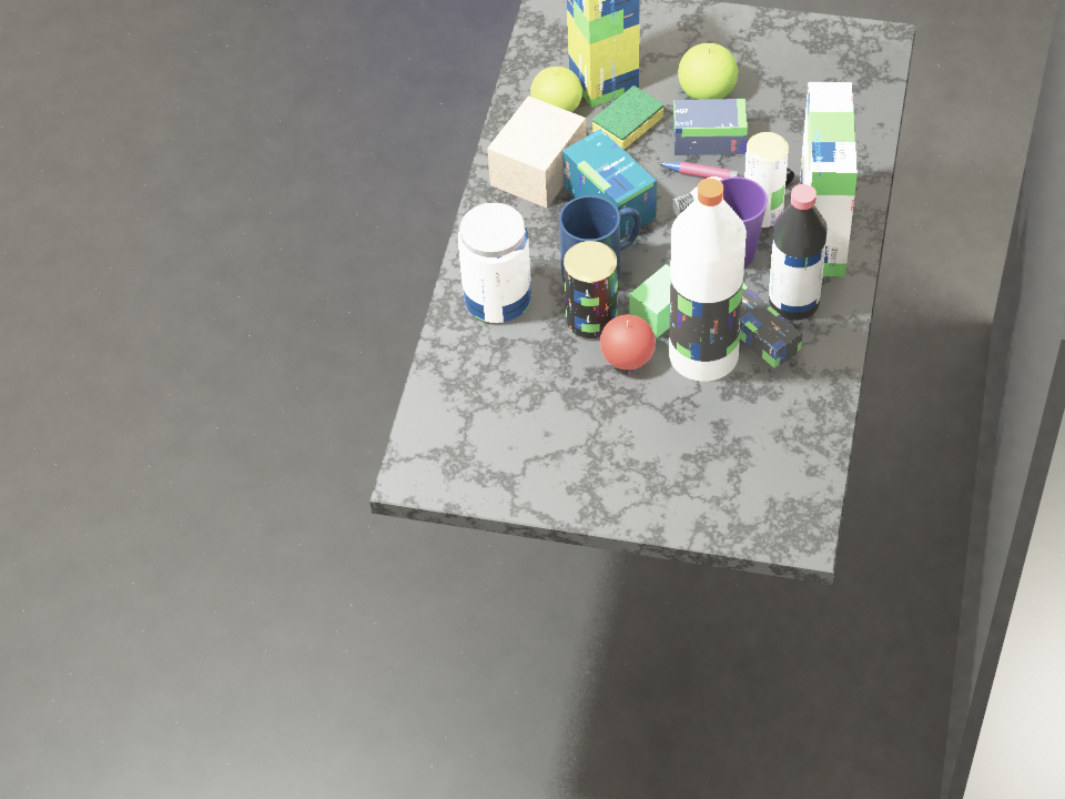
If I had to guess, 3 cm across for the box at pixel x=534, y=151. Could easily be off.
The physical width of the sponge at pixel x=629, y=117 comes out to 6 cm.
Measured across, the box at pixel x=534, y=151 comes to 9 cm.
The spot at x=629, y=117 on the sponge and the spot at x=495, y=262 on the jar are 39 cm apart.
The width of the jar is 8 cm.
